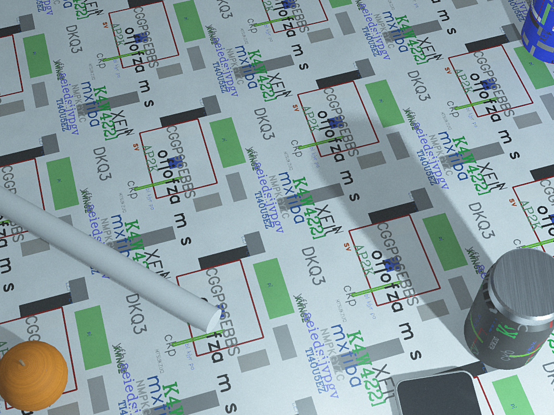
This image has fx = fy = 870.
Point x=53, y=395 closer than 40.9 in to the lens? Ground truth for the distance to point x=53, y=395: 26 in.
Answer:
Yes
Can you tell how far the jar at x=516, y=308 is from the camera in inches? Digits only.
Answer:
24
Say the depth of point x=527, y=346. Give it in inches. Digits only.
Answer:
25.4
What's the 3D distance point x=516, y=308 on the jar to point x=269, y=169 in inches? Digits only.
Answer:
10.8
